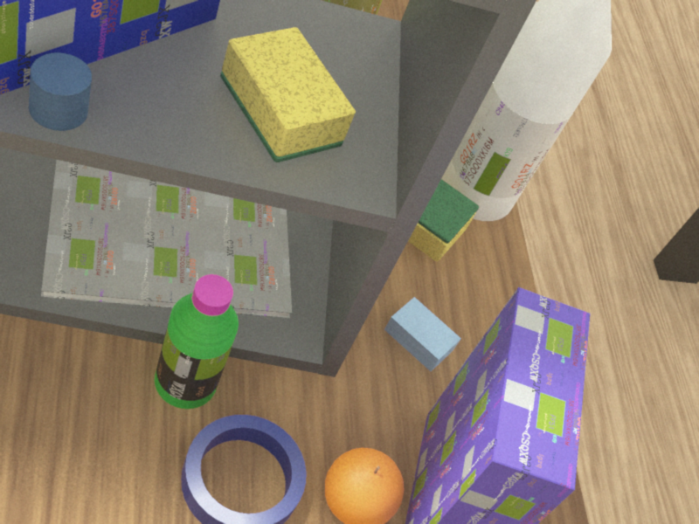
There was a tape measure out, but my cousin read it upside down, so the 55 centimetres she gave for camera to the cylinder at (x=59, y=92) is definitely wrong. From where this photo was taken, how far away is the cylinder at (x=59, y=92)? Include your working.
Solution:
True span ~ 3.9 cm
Edges: (30, 90), (89, 93)
Span in pixels = sqrt((89 - 30)**2 + (93 - 90)**2) = 59 px
Focal length ~ 1030 px
Depth = focal length * true span / span in pixels = 1030 * 3.9 / 59 = 68.1 cm
